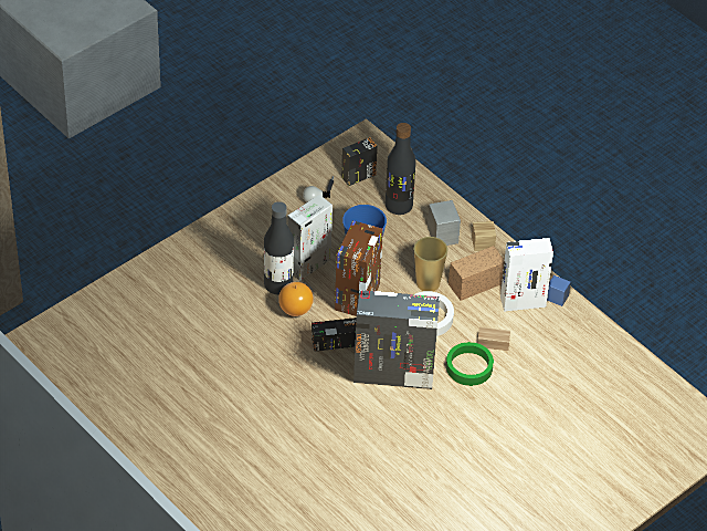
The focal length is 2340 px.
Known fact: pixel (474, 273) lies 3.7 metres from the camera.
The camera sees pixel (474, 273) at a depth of 3.7 metres.
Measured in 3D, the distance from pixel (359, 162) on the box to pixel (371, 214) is 0.13 metres.
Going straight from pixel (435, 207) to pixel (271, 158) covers 1.21 metres.
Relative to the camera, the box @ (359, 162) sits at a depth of 3.87 metres.
